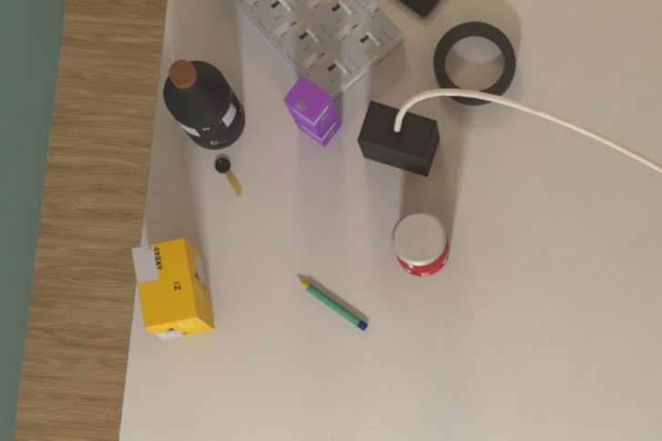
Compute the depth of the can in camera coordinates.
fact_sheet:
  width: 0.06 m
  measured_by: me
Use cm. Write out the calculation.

True span ≈ 6.0 cm (your figure)
Endpoints: (395, 252), (446, 235)
Span in pixels = √((446 − 395)² + (252 − 235)²) = 54 px
Focal length ≈ 2360 px
Depth = focal length × true span / span in pixels = 2360 × 6.0 / 54 = 262.2 cm
